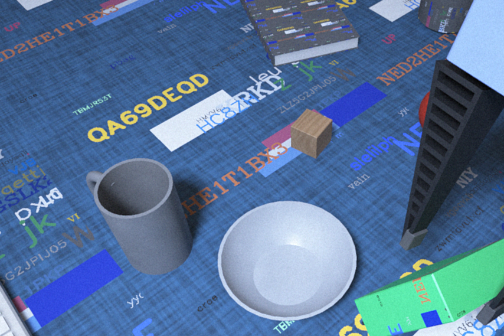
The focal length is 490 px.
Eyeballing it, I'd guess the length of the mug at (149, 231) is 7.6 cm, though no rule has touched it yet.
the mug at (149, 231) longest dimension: 11 cm
